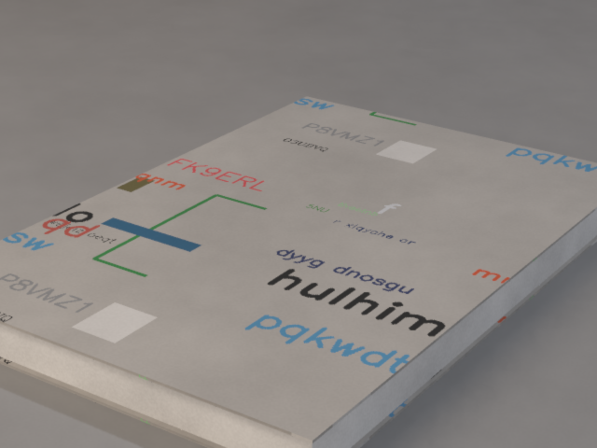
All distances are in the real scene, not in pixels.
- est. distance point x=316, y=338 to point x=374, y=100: 274 mm
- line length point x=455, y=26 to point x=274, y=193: 310 mm
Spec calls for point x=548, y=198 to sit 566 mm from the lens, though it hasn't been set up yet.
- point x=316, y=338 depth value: 415 mm
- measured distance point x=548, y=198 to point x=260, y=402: 184 mm
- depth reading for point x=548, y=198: 518 mm
